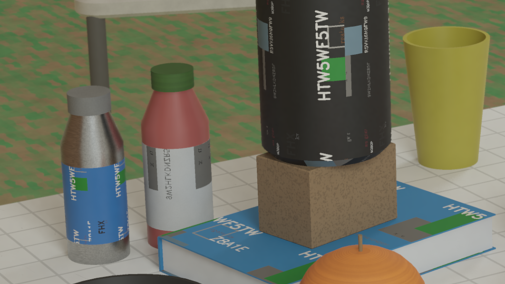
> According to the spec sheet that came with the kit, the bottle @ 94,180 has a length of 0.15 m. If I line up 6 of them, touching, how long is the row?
That comes to 0.9 m.
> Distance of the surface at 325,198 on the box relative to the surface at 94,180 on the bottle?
0.2 m
